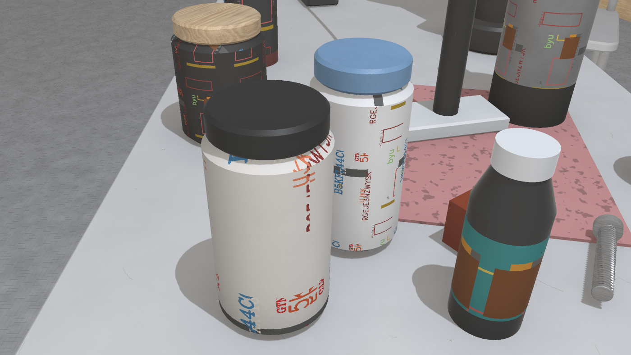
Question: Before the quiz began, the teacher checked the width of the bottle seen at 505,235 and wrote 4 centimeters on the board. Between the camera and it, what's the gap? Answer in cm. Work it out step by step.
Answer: True size = 4.0 cm (given)
Endpoints: (464, 220), (546, 245)
Size in pixels = sqrt((546 - 464)^2 + (245 - 220)^2) = 86 px
Focal length ≈ 540 px
Distance = focal length * true size / size in pixels = 540 * 4.0 / 86 = 25.1 cm
